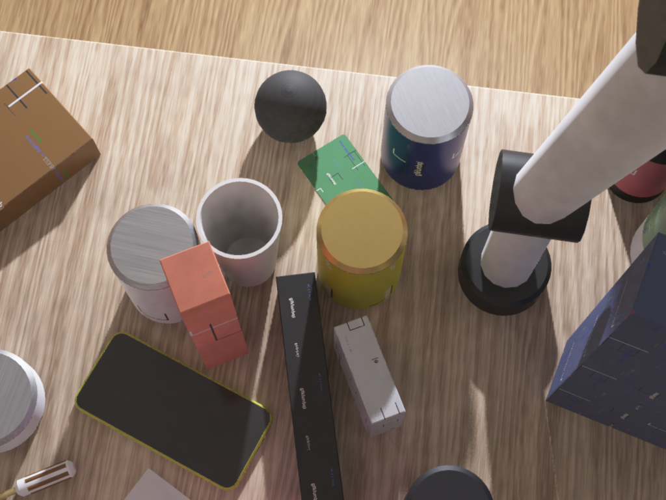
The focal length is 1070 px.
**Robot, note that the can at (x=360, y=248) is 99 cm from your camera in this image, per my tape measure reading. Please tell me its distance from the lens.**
99 cm

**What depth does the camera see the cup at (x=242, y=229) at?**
about 110.5 cm

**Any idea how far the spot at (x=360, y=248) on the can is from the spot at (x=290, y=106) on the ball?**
about 19.4 cm

